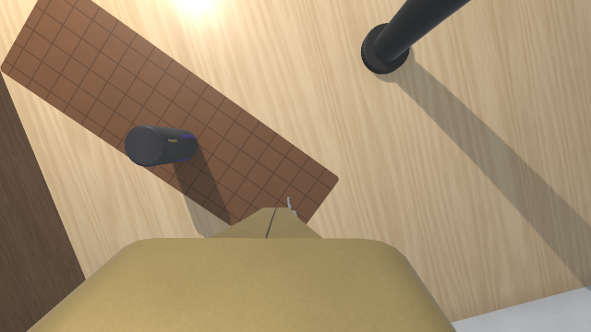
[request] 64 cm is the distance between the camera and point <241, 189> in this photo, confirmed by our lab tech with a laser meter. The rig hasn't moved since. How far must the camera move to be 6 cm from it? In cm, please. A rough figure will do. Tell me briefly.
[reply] That comes to 58 cm.
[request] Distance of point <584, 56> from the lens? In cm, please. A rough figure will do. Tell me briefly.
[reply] That's 61 cm.
